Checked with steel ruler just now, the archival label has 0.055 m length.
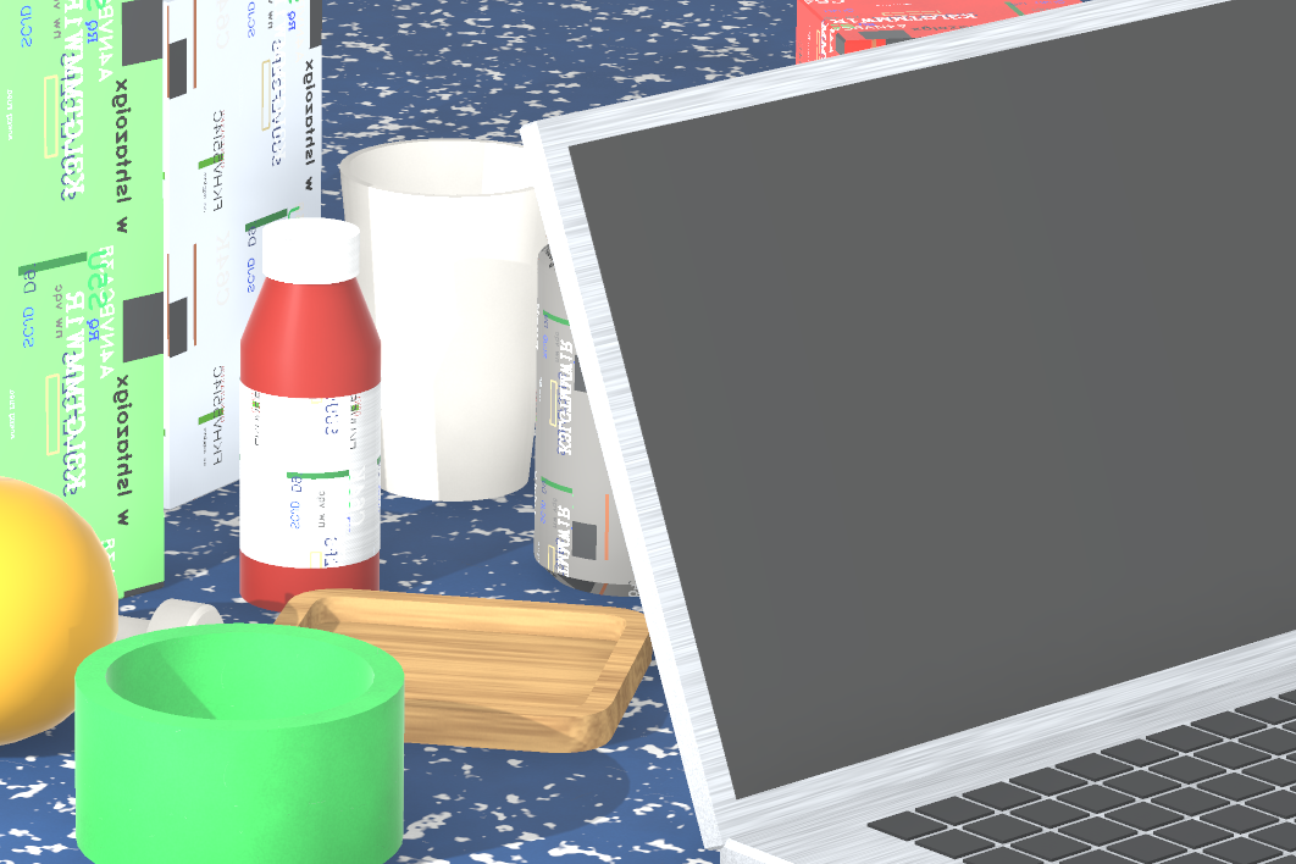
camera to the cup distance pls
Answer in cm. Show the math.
Physical size ≈ 5.2 cm
Edges: (375, 329), (536, 307)
Size in pixels = √((536 − 375)² + (329 − 307)²) = 162 px
Focal length ≈ 7480 px
Depth = focal length × physical size ÷ size in pixels = 7480 × 5.2 ÷ 162 = 240.1 cm
